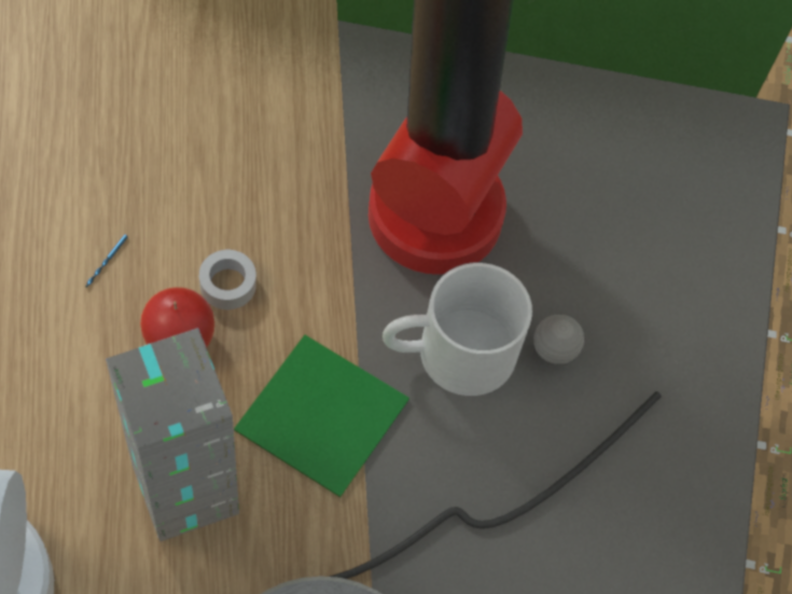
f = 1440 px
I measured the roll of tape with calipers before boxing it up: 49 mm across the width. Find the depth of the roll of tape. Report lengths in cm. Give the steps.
True size: about 4.9 cm (your figure)
Edge pixels: (199, 279), (255, 279)
Size in the image = 255 - 199 = 56 px
Depth = focal length * true size / size in the image = 1440 * 4.9 / 56 = 126.0 cm
